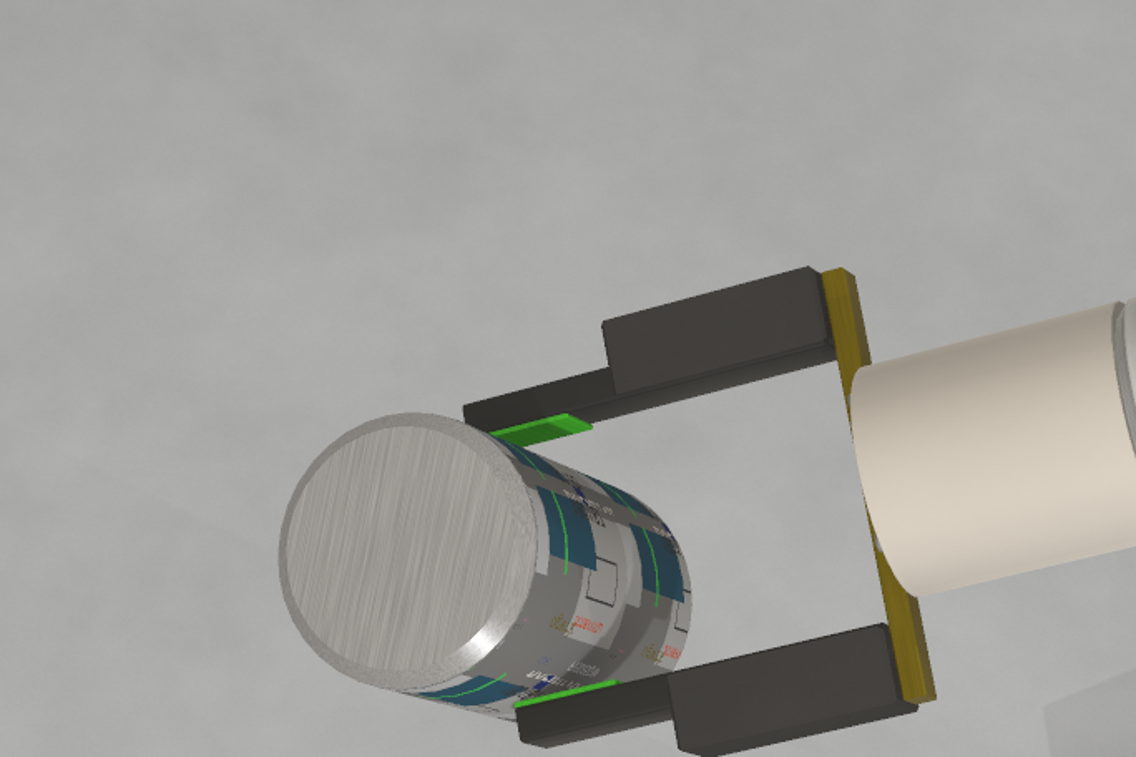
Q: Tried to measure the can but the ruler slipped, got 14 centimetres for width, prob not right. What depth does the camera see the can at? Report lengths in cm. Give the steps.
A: True size ≈ 6.5 cm
Edges: (451, 706), (519, 447)
Size in the image = √((519 - 451)² + (706 - 447)²) = 268 px
Focal length ≈ 4250 px
Depth = focal length × true size / size in the image = 4250 × 6.5 / 268 = 103.1 cm
